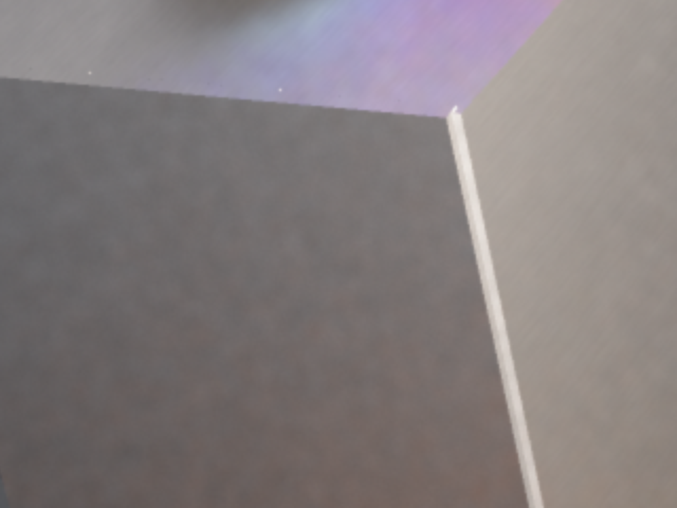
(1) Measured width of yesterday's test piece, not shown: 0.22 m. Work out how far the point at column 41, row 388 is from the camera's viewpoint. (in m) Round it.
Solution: That's 1.7 m.
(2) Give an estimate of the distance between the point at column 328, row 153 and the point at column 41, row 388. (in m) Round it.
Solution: I'd say 0.2 m.
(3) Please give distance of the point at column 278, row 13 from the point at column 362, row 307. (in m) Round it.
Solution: Roughly 0.1 m in a straight line.
